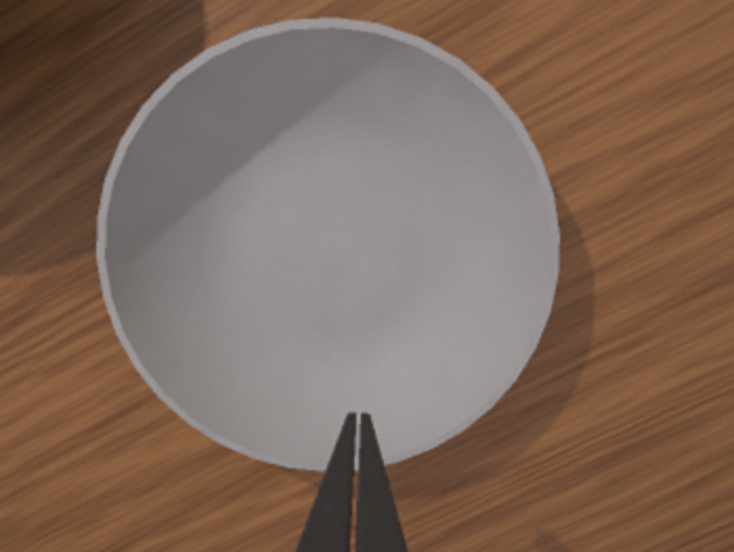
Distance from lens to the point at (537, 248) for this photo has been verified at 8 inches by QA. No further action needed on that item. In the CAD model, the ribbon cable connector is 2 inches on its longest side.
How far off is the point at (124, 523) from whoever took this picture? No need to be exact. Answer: 10 inches
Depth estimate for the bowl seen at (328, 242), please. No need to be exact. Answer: 9 inches
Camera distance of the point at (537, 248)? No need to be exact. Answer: 8 inches
